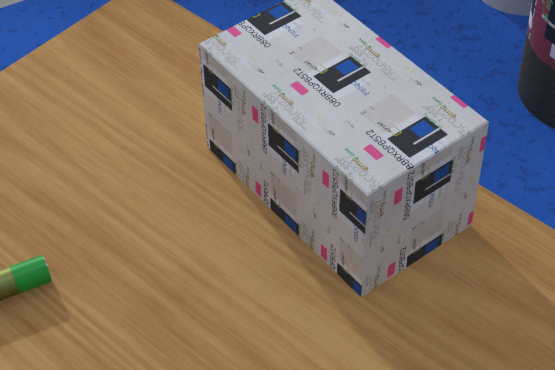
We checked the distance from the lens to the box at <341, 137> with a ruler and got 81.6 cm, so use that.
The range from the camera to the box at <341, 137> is 81.6 cm.
